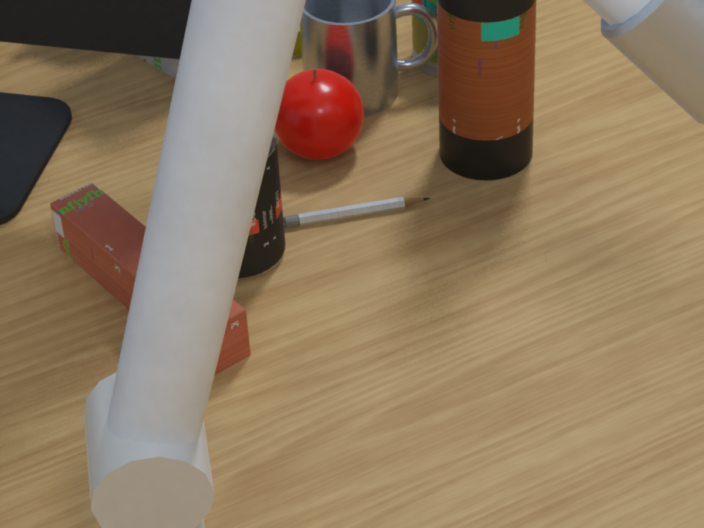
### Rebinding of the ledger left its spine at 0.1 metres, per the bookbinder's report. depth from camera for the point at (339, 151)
About 1.53 metres.

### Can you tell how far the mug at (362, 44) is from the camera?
About 1.54 metres.

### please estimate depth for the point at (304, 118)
About 1.5 metres.

